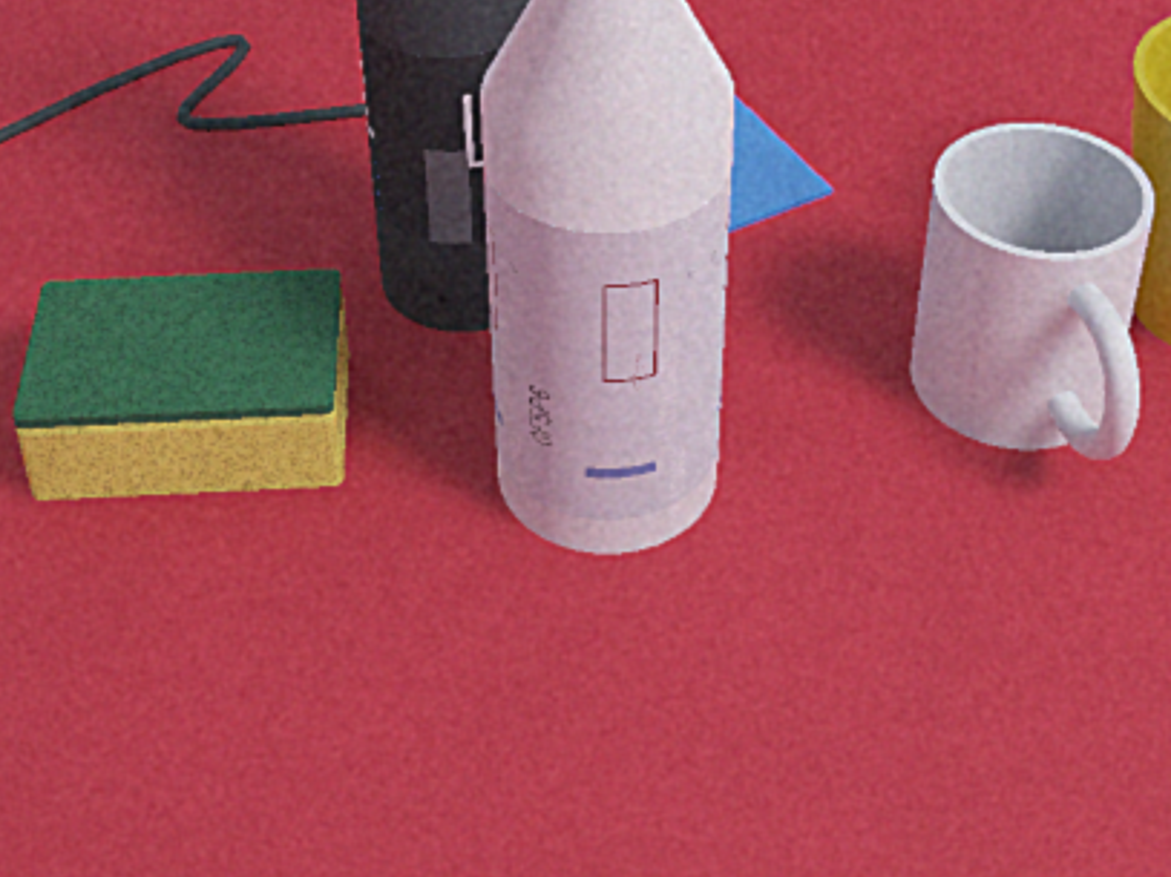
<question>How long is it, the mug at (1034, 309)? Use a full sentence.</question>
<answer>The true length of the mug at (1034, 309), not its pixel size, is 10.3 cm.</answer>
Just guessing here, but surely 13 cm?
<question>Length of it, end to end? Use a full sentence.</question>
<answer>The longest visible dimension of the mug at (1034, 309) is 10.3 cm.</answer>
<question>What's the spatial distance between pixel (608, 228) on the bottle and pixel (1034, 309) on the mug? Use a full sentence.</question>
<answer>The vector from pixel (608, 228) on the bottle to pixel (1034, 309) on the mug has a length of 15.2 cm.</answer>
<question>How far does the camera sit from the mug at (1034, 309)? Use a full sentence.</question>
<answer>Relative to the camera, the mug at (1034, 309) sits at a depth of 61.6 cm.</answer>
